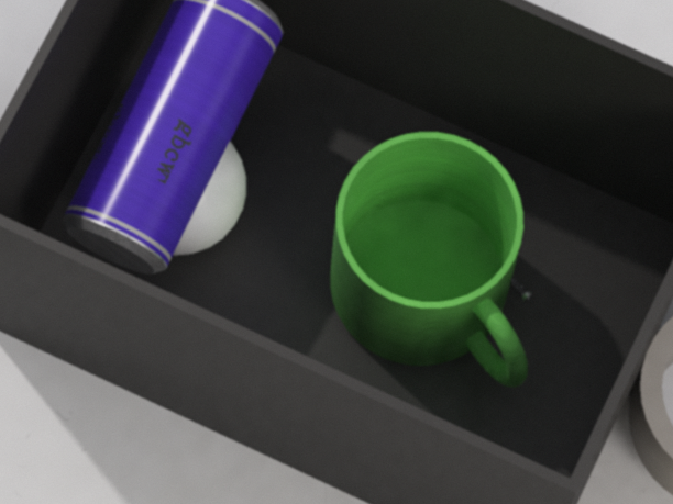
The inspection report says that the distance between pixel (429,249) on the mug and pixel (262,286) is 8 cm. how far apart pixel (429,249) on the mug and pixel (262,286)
8 cm.

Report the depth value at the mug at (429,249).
151 cm.

